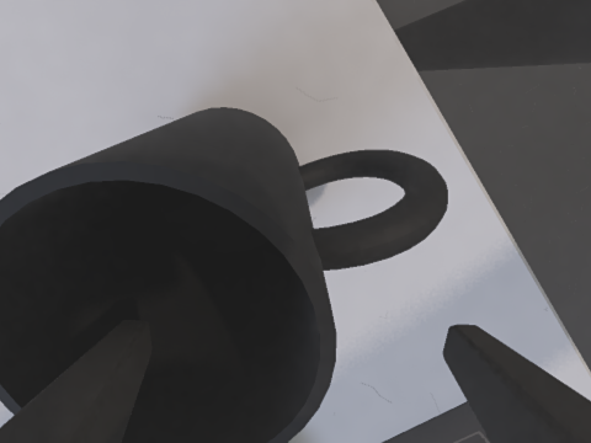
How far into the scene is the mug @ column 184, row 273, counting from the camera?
152 millimetres
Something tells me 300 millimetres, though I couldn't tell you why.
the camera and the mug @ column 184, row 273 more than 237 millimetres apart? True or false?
false
